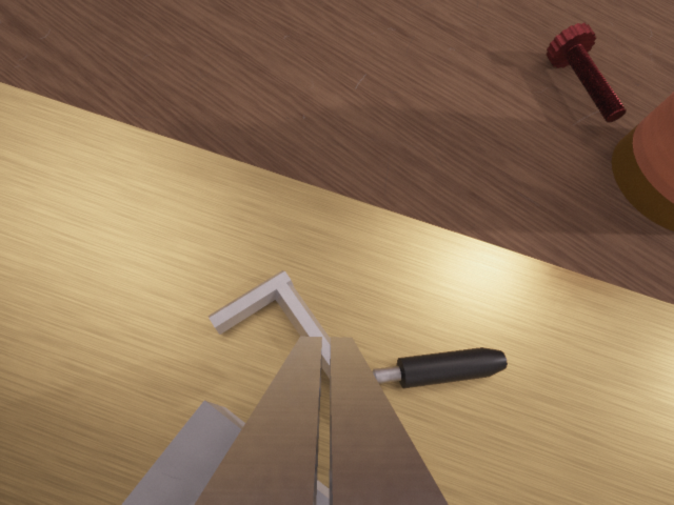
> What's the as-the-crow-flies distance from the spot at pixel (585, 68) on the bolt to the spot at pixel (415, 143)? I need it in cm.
10.6 centimetres
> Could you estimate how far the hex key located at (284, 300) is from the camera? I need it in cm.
15.8 centimetres
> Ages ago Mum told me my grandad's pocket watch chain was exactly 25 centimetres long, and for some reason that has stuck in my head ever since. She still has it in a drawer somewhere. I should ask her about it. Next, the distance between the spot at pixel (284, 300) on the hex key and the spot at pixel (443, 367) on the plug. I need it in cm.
6.5 centimetres
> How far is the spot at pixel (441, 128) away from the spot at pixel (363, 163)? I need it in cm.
4.9 centimetres
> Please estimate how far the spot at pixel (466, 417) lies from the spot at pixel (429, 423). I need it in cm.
1.5 centimetres
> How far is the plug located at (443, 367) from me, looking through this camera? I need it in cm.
14.9 centimetres
